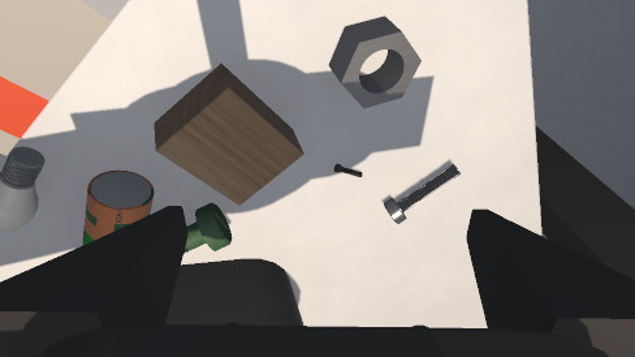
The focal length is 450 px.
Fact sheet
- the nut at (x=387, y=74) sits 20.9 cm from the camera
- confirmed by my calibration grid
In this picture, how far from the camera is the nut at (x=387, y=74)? 20.9 cm
